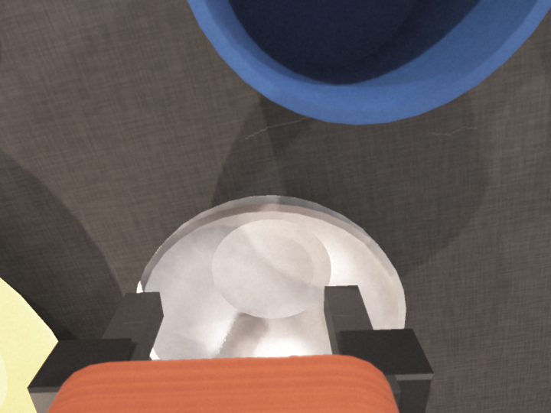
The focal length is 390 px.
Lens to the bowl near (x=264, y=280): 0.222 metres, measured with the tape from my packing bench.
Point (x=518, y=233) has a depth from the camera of 0.213 metres.
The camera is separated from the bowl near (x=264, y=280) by 0.222 metres.
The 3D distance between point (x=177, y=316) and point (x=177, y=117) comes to 0.104 metres.
